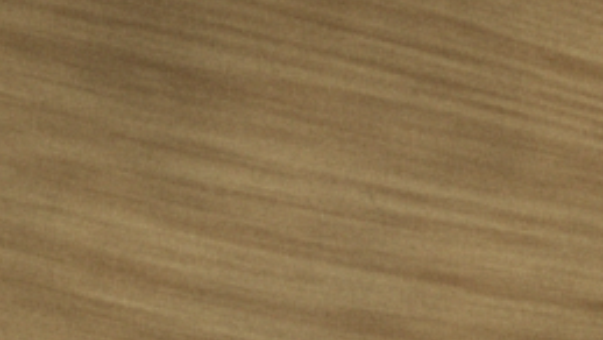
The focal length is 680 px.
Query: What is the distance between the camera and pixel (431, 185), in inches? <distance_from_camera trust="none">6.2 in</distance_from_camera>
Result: Approx. 7.7 in
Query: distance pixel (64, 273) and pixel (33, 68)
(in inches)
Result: Approx. 2.4 in
